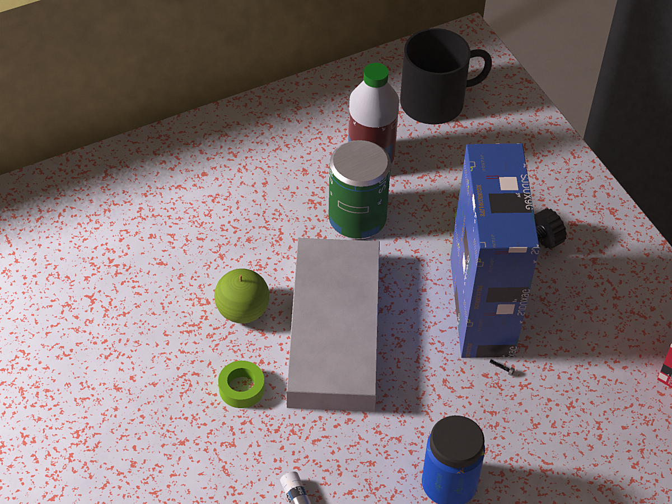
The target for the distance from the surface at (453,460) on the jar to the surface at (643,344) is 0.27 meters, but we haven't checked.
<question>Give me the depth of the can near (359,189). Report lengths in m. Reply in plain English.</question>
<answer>Approximately 1.59 meters.</answer>
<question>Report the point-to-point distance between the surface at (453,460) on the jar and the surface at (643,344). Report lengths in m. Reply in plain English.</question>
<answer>They're about 0.34 meters apart.</answer>
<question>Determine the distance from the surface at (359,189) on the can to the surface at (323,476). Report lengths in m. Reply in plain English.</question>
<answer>About 0.35 meters.</answer>
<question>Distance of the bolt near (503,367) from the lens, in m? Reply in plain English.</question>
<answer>Depth: 1.55 meters.</answer>
